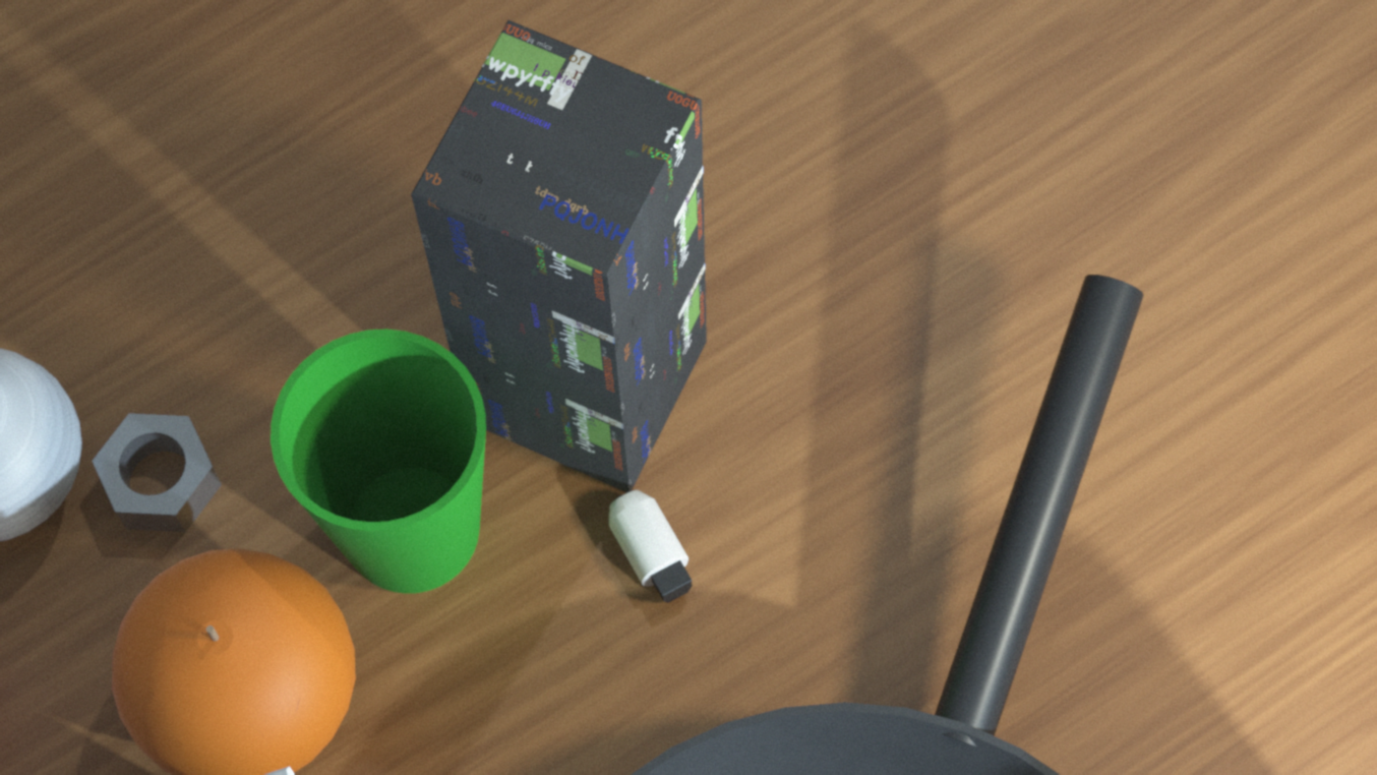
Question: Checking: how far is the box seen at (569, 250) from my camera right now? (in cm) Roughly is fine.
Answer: The depth of the box seen at (569, 250) is 86 cm.

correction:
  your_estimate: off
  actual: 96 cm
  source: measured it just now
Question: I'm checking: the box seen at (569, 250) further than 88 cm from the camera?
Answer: Yes.

